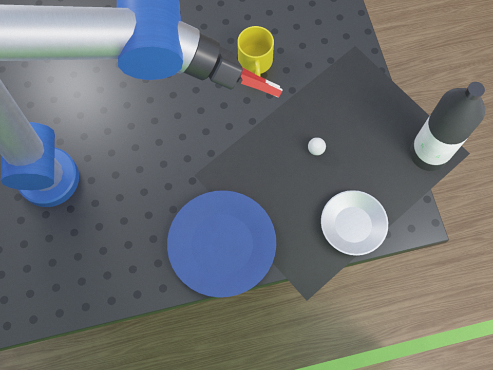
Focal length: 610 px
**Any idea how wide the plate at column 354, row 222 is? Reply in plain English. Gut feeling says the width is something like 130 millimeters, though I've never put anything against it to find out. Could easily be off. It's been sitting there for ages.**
Roughly 143 millimeters.

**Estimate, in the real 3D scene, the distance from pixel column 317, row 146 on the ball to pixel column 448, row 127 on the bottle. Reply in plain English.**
It comes to 299 millimeters.

